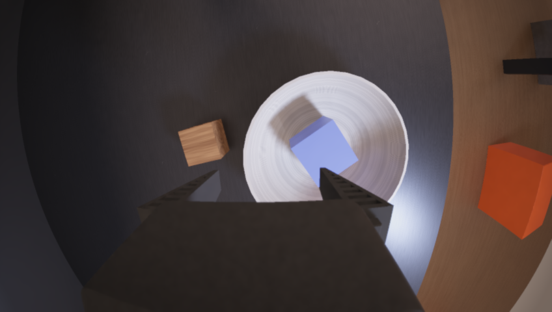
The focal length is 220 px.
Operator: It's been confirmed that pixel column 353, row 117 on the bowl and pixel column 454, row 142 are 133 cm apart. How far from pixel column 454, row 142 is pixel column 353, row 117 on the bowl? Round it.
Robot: 133 cm
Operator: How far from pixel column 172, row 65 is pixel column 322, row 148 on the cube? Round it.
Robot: 23 cm
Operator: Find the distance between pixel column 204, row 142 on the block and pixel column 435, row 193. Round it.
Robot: 37 cm
